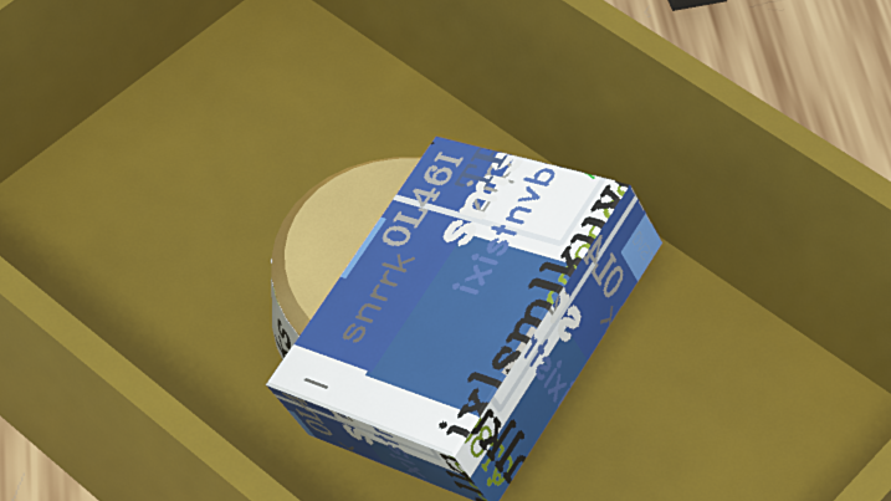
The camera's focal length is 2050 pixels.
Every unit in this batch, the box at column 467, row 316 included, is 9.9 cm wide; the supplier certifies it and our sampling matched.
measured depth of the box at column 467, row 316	73.9 cm
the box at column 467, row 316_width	9.9 cm
